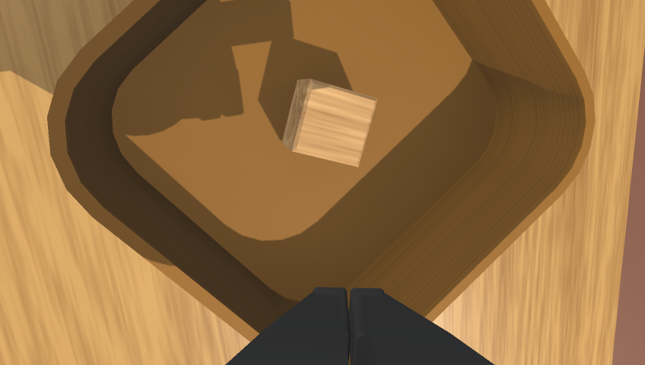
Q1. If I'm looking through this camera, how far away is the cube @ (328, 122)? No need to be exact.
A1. 0.16 m

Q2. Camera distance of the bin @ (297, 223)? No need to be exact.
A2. 0.19 m

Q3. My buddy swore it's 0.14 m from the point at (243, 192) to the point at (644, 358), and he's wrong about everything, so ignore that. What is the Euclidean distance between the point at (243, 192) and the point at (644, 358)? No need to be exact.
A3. 0.3 m

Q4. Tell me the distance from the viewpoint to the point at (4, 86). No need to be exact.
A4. 0.15 m

